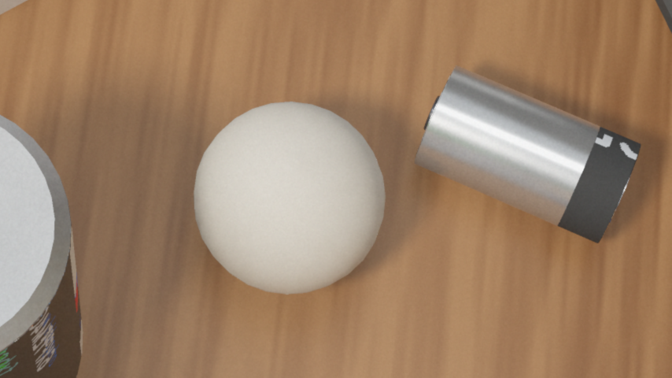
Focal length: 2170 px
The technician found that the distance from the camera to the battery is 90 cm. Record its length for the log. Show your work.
Distance from the camera ≈ 90.0 cm (from the question)
Endpoints: (429, 112), (622, 194)
Span in the image = √((622 - 429)² + (194 - 112)²) = 210 px
Physical span = distance from the camera × span in the image / focal length = 90.0 × 210 / 2170 = 8.7 cm
